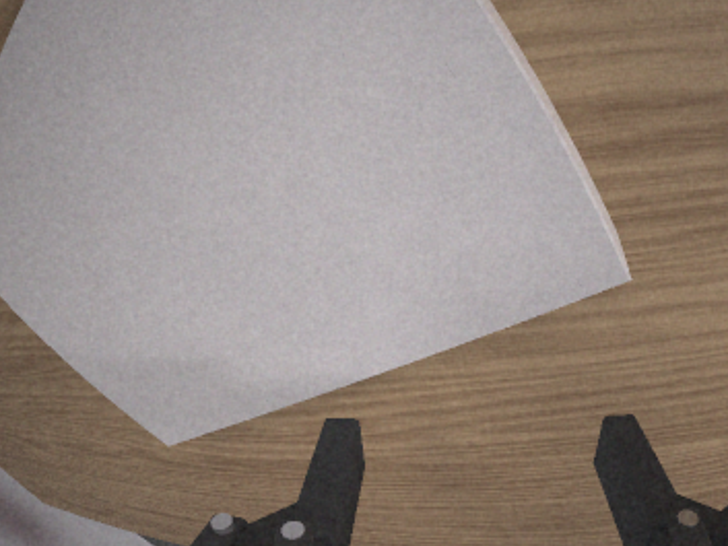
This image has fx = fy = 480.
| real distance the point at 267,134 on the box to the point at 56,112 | 7.3 cm |
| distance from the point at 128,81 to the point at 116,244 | 5.8 cm |
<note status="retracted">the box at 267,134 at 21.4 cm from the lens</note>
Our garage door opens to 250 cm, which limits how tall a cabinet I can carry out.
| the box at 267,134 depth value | 11.1 cm |
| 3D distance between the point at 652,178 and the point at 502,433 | 13.3 cm |
